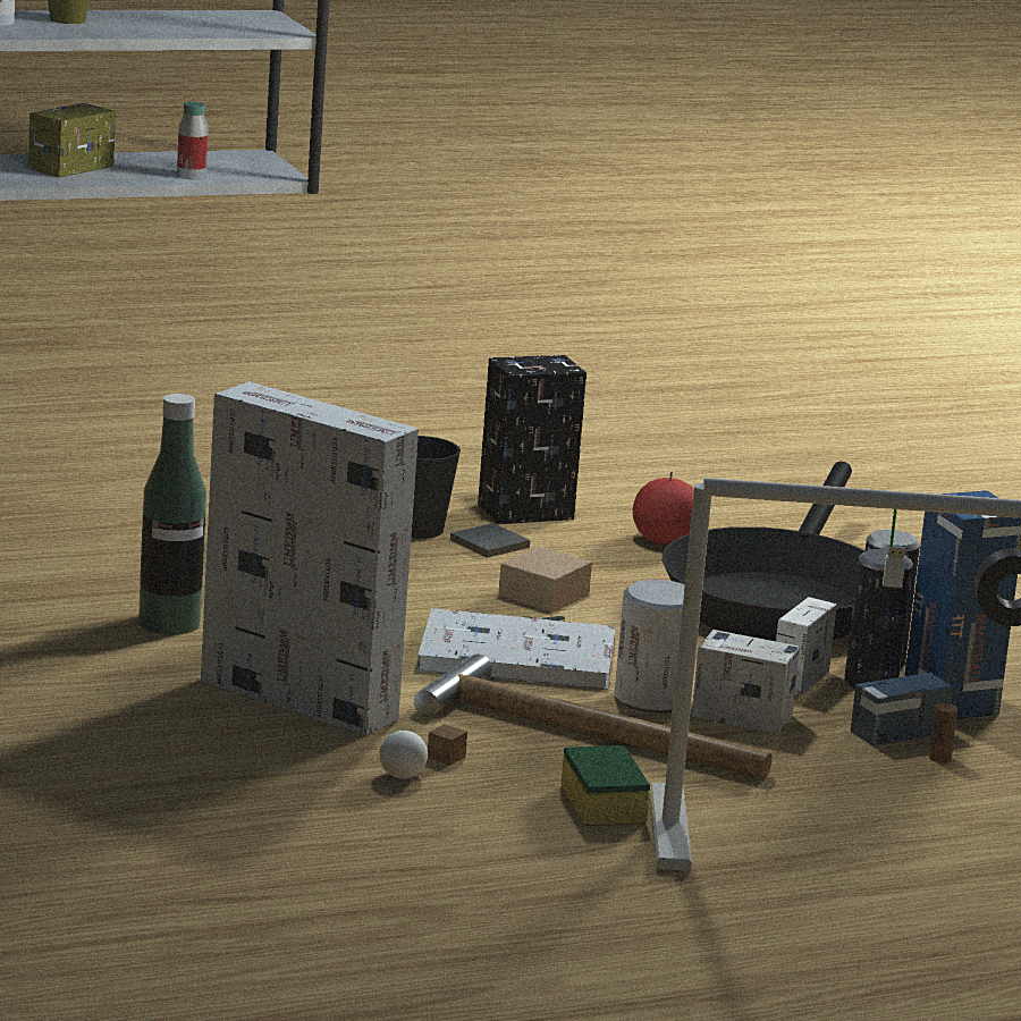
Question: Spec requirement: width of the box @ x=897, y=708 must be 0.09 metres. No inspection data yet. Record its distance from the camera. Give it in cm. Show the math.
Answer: True size ~ 5.8 cm
Endpoints: (897, 679), (906, 739)
Size in pixels = sqrt((906 - 897)**2 + (739 - 679)**2) = 61 px
Focal length ~ 3400 px
Depth = focal length * true size / size in pixels = 3400 * 5.8 / 61 = 323.3 cm
